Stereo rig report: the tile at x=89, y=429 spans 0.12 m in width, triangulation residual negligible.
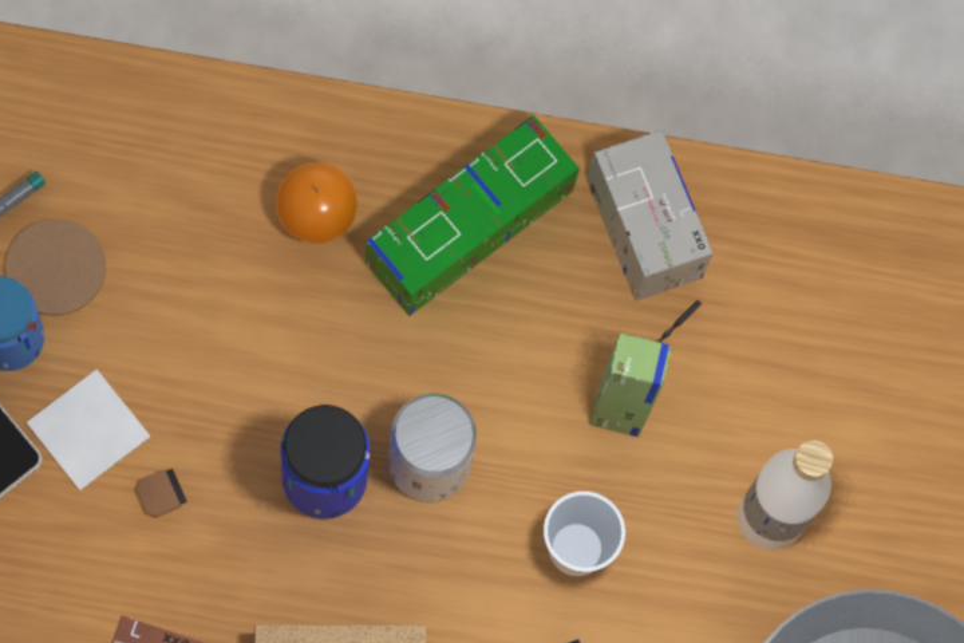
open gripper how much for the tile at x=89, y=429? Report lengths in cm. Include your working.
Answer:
Actual size ≈ 12.0 cm (given)
There's nothing to calculate: the width is 12.0 cm.
